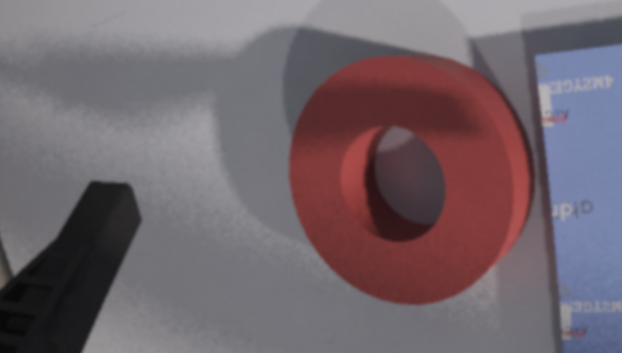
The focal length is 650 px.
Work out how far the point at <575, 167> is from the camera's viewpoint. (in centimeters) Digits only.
15.3
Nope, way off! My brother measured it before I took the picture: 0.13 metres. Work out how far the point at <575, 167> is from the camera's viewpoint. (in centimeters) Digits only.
13
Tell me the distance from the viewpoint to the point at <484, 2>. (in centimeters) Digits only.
14.2
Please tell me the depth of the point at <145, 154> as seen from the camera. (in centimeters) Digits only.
22.1
